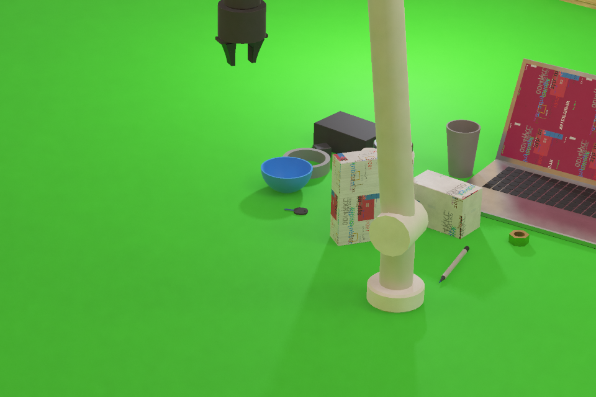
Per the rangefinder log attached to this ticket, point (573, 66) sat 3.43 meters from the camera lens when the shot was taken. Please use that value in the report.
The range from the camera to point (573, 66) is 3.43 meters.
